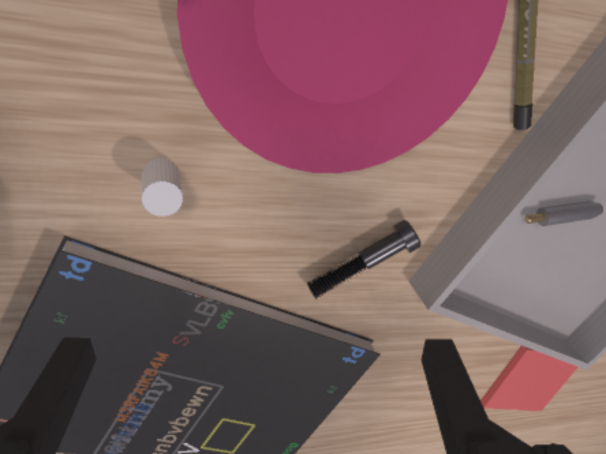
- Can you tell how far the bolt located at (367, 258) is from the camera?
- 28.8 centimetres
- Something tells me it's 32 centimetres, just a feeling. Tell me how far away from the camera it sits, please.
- 28.8 centimetres
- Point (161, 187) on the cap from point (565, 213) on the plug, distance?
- 23.9 centimetres
